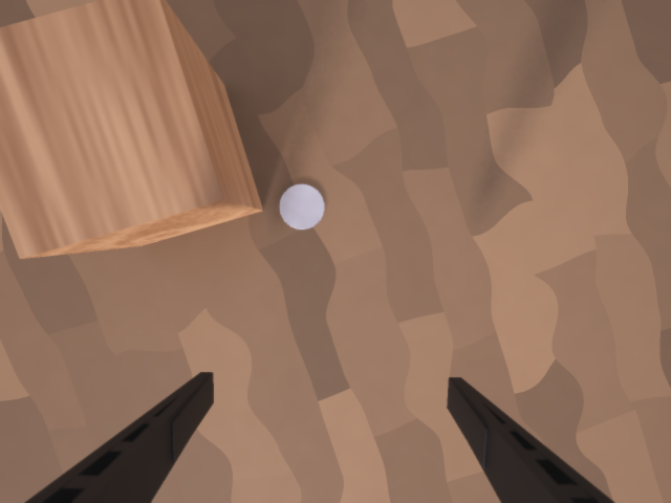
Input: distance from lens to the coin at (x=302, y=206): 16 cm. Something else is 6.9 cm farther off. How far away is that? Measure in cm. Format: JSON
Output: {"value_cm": 22.9}
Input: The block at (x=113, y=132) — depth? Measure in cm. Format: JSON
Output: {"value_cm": 9.4}
